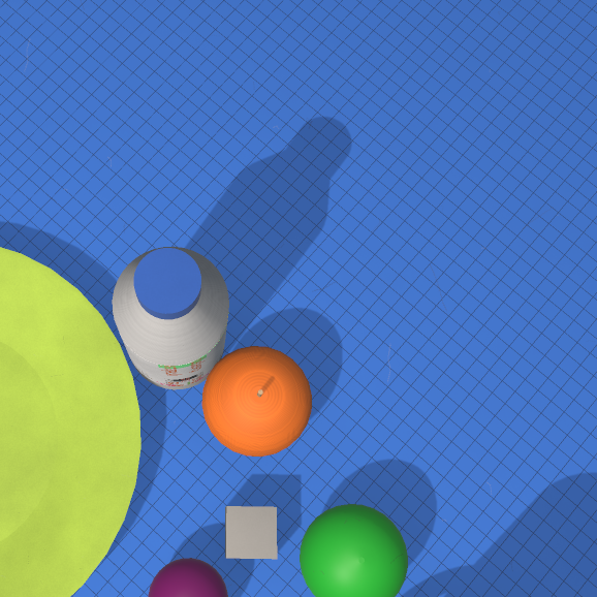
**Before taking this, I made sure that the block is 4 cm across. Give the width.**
4 cm

